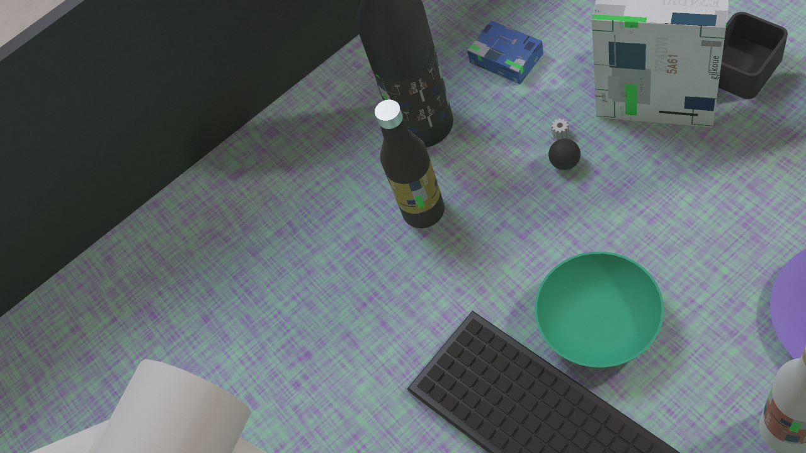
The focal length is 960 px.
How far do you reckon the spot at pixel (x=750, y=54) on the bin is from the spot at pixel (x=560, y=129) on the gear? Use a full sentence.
Going straight from the spot at pixel (x=750, y=54) on the bin to the spot at pixel (x=560, y=129) on the gear covers 0.289 m.
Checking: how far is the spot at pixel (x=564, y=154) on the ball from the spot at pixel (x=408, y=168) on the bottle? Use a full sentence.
A straight line from the spot at pixel (x=564, y=154) on the ball to the spot at pixel (x=408, y=168) on the bottle would be 0.226 m long.
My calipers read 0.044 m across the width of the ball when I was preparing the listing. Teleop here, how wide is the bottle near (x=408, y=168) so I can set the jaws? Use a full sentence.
For the bottle near (x=408, y=168), the width is 0.061 m.
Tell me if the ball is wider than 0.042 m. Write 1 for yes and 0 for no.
1
